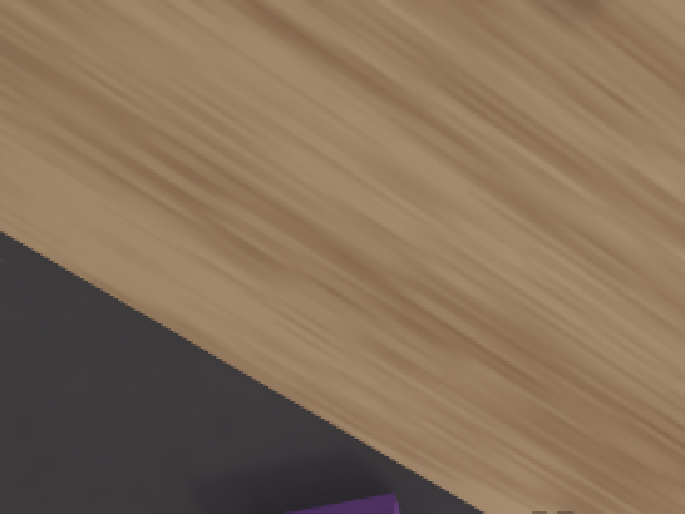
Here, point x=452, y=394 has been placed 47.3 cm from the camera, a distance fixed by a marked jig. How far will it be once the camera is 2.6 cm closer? 44.7 cm
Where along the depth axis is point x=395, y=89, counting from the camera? 42.1 cm
